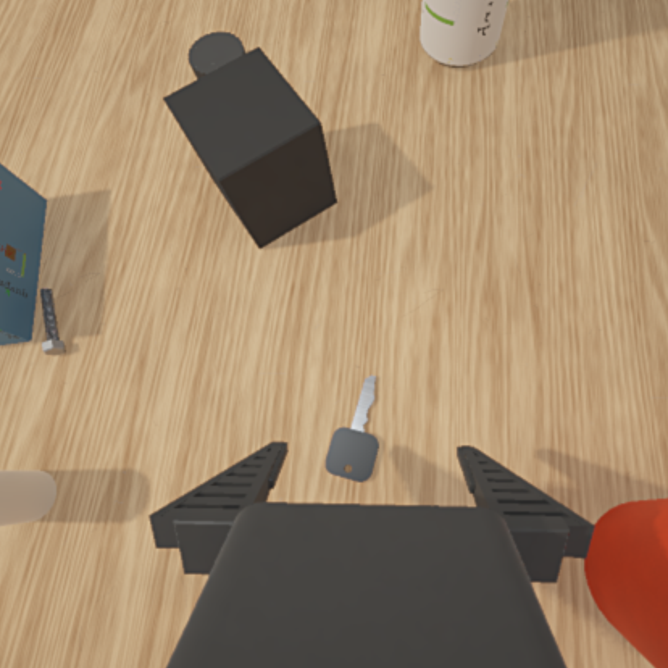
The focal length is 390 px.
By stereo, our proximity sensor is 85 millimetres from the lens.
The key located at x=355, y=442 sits 195 millimetres from the camera.
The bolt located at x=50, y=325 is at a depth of 239 millimetres.
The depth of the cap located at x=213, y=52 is 284 millimetres.
